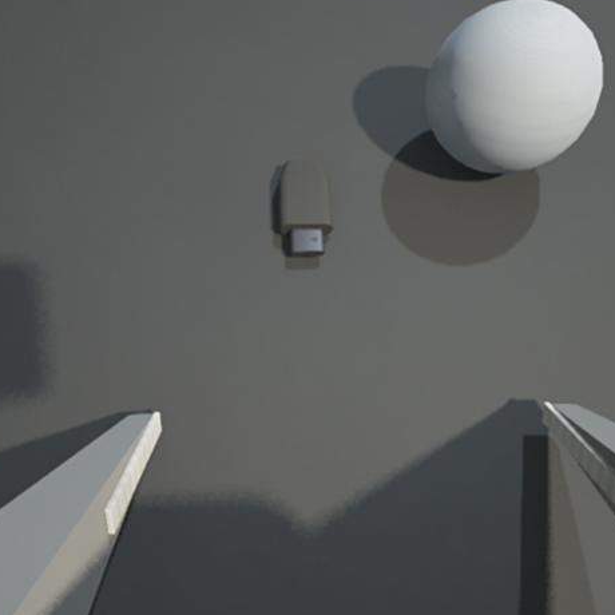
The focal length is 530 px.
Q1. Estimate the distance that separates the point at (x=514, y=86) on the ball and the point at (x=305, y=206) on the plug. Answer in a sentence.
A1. The distance is about 5.2 cm.

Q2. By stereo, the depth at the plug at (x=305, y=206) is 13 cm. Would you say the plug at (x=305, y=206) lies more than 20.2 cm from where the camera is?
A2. no

